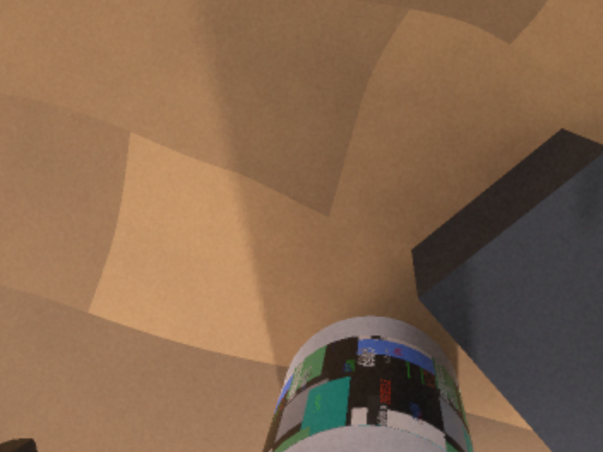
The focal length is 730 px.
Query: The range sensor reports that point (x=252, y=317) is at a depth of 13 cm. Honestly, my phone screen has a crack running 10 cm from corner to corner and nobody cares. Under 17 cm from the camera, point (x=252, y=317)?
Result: yes
